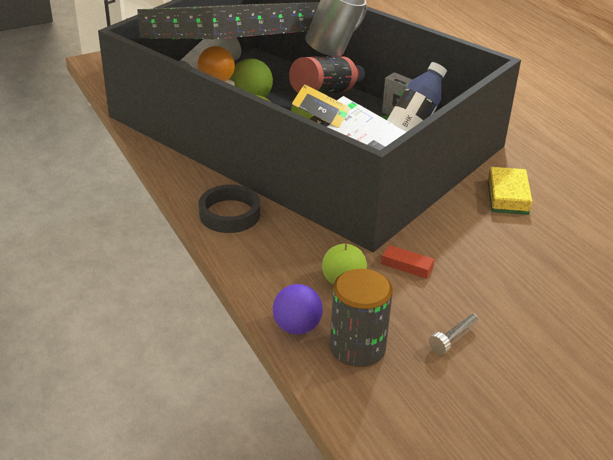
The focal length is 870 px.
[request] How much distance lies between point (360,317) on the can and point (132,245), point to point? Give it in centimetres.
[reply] 150.2 cm.
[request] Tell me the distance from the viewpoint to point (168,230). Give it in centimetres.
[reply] 251.6 cm.
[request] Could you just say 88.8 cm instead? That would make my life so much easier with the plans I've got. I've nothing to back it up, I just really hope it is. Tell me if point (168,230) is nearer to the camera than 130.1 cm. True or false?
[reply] False.
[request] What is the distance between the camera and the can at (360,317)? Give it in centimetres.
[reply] 106.6 cm.
